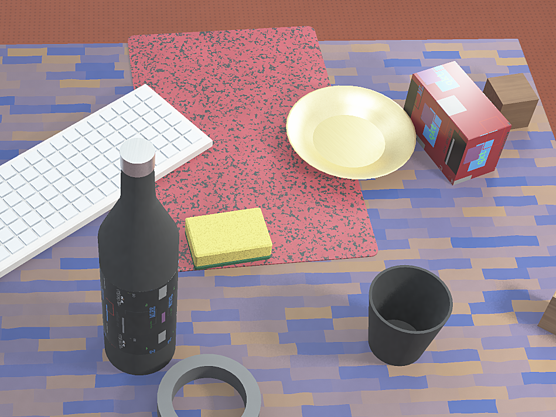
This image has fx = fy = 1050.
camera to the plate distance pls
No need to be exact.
132 cm.
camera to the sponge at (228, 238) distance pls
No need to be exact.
118 cm.
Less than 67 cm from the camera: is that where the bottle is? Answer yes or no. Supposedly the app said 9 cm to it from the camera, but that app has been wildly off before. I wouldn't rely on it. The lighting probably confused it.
No.
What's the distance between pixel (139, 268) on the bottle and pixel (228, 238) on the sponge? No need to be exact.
24 cm.
